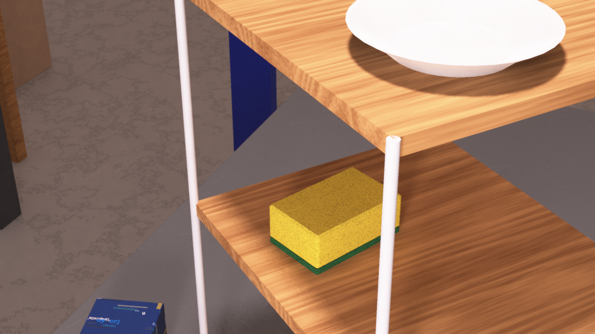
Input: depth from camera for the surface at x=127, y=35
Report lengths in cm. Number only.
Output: 415.9
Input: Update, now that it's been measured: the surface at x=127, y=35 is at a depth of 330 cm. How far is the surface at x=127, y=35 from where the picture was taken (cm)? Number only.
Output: 330
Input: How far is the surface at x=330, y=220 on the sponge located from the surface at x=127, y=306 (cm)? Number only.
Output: 25.8
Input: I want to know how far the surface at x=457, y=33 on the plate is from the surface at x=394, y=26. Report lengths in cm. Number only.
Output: 3.5
